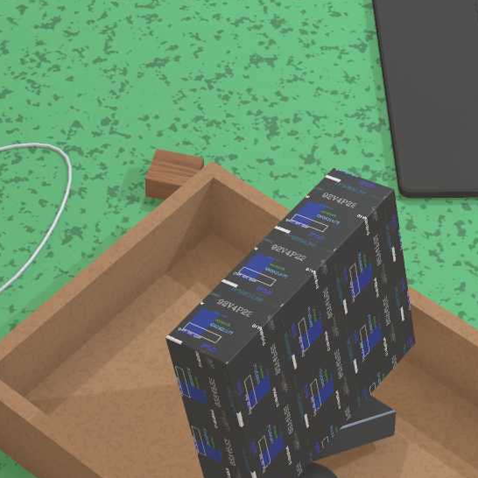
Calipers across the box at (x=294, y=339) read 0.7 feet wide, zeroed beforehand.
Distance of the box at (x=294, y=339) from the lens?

about 3.8 feet

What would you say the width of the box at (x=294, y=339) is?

0.7 feet

